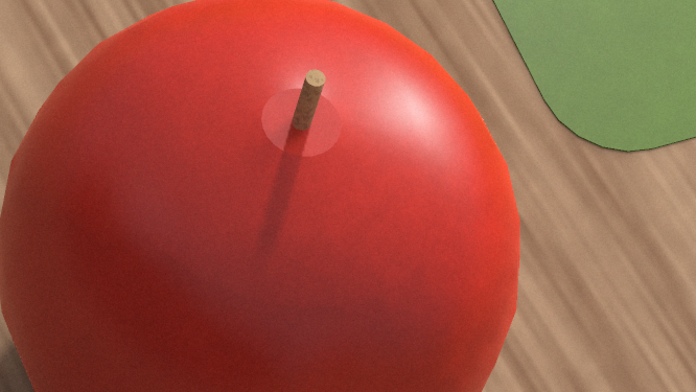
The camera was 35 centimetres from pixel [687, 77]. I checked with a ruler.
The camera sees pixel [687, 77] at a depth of 35 centimetres.
